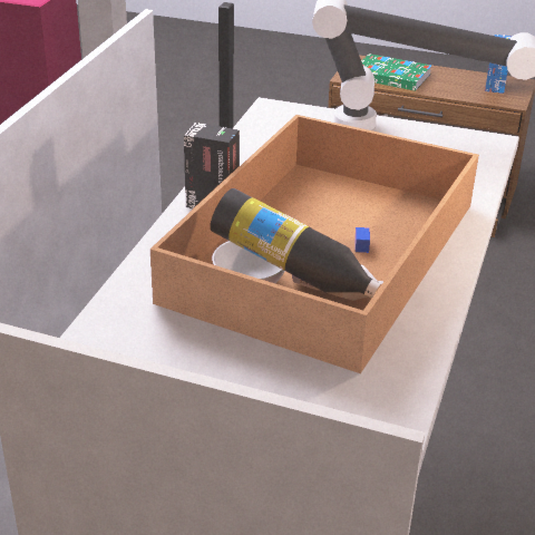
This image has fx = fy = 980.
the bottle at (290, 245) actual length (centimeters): 31
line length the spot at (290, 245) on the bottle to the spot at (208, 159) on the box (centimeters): 36
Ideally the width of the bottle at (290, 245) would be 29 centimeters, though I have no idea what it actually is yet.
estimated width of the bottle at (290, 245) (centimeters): 9
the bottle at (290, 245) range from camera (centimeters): 167
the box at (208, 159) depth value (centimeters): 195
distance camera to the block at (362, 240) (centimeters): 186
